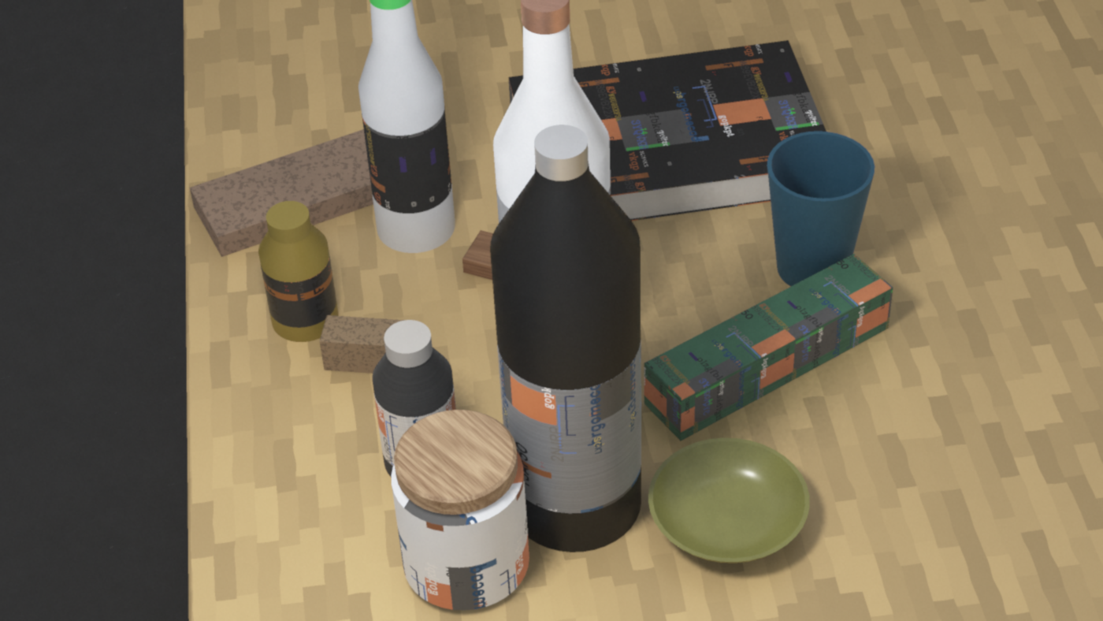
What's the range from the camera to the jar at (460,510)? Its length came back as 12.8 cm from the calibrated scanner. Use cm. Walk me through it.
Physical size ~ 12.8 cm (given)
Endpoints: (452, 410), (466, 609)
Size in the image = sqrt((466 - 452)**2 + (609 - 410)**2) = 199 px
Focal length ~ 2010 px
Depth = focal length * physical size / size in the image = 2010 * 12.8 / 199 = 129.3 cm
